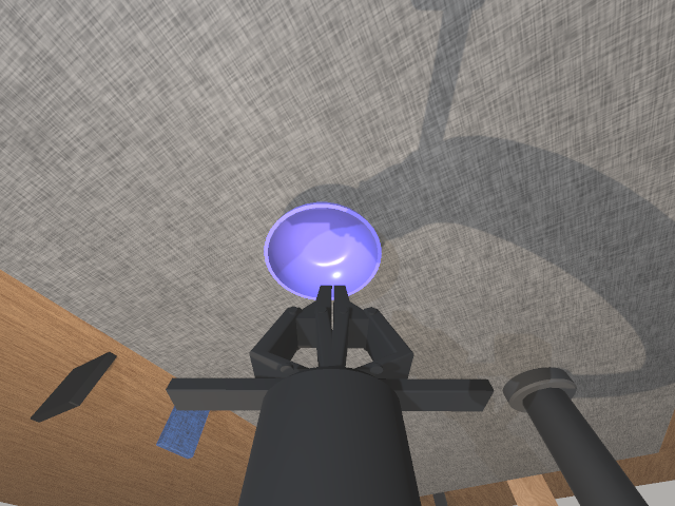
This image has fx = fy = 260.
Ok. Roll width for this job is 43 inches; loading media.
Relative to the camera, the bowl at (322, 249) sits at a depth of 10 inches.
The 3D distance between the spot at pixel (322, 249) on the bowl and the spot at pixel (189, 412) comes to 62 inches.
